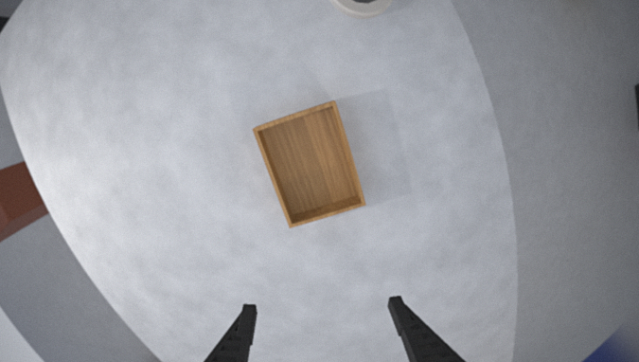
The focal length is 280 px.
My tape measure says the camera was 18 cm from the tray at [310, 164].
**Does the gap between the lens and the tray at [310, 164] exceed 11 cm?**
yes

